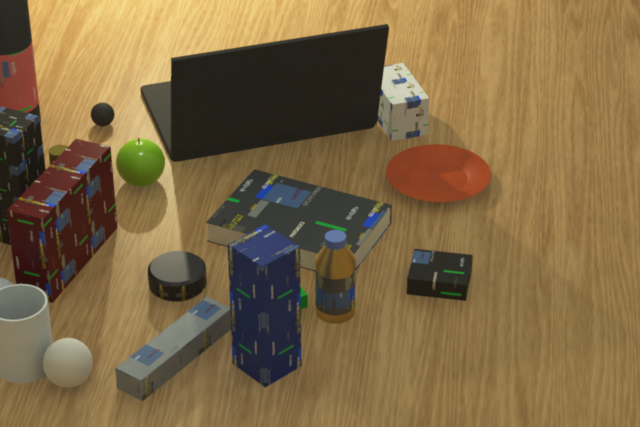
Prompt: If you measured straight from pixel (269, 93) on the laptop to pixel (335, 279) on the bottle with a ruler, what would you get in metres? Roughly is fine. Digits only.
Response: 0.5

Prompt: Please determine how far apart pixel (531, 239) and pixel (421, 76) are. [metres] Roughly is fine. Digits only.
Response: 0.5

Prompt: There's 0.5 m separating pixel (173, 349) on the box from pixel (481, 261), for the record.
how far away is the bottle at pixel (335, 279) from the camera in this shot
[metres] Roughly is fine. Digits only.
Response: 2.4

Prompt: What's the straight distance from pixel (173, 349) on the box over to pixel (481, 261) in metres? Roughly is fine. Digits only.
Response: 0.5

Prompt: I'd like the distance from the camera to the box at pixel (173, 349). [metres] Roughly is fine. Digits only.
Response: 2.3

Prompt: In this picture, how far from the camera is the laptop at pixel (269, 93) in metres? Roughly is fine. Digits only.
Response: 2.7

